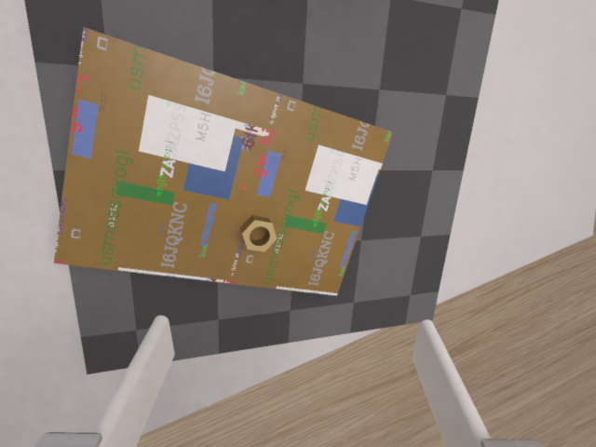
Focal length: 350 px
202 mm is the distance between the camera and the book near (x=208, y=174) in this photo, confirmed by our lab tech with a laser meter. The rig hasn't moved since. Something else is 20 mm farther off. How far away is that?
222 mm.
